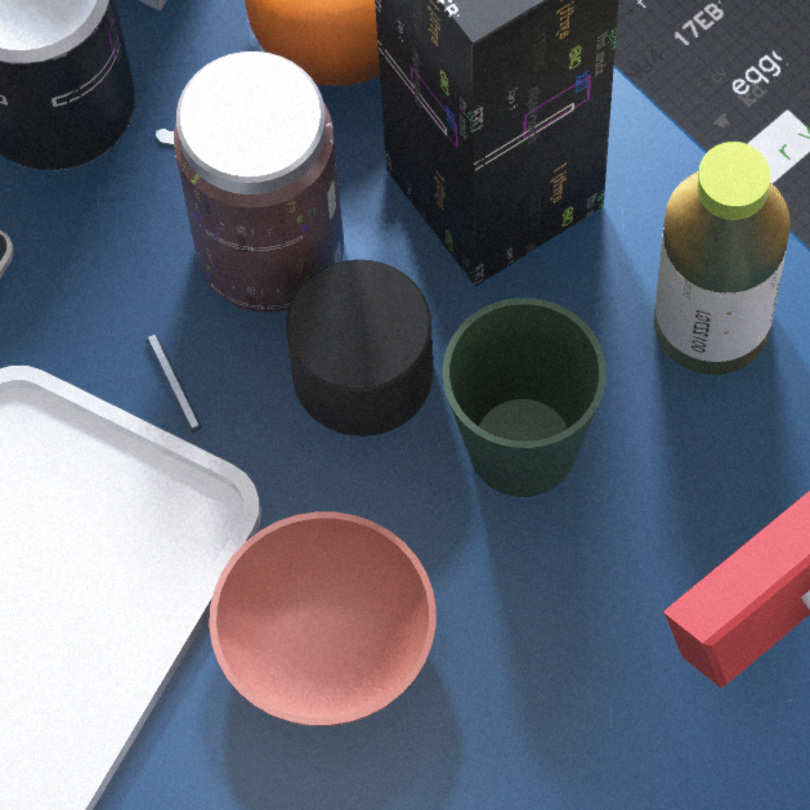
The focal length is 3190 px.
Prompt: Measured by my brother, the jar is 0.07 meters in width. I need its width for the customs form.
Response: 0.07 meters

